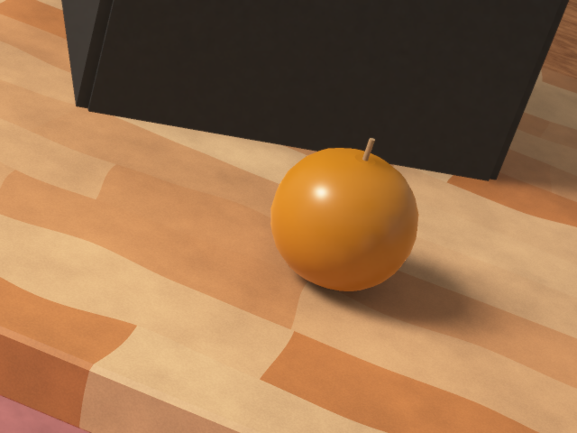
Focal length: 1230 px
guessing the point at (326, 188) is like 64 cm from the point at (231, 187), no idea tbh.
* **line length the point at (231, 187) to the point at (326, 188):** 11 cm
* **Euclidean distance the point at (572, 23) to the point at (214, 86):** 235 cm
